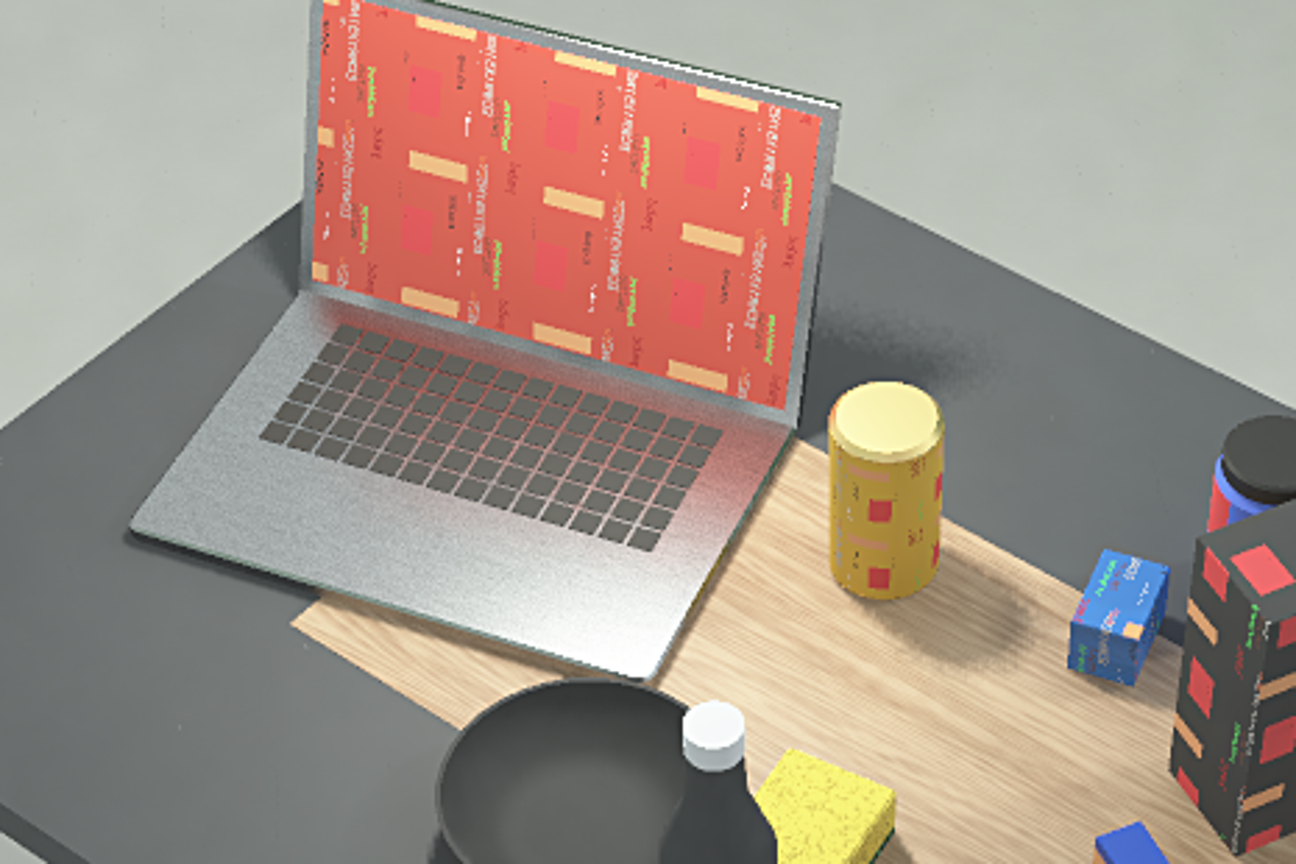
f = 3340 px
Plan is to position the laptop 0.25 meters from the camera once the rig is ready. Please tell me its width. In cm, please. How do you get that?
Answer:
Distance ≈ 209.1 cm
Edge pixels: (301, 265), (800, 416)
Size in the image = √((800 - 301)² + (416 - 265)²) = 521 px
Real size = distance · size in the image / focal length = 209.1 · 521 / 3340 = 32.6 cm
